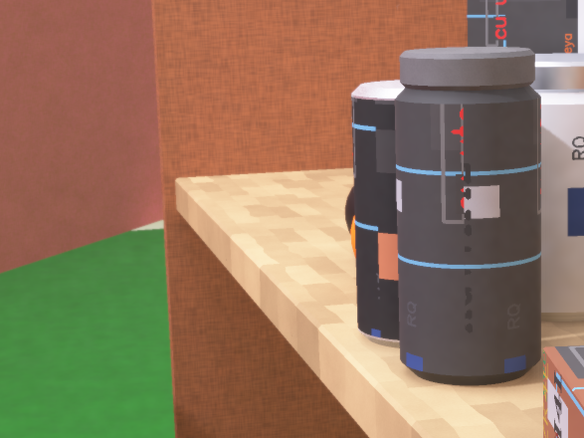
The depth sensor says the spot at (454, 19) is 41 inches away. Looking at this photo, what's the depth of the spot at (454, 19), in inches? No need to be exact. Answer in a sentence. Along the camera's viewing axis, the spot at (454, 19) is 41 inches out.
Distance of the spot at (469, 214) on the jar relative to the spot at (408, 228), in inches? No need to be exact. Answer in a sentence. The direct distance between the spot at (469, 214) on the jar and the spot at (408, 228) works out to 1 inch.
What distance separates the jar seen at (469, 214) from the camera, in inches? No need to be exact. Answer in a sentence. The distance between the lens and the jar seen at (469, 214) is 18 inches.
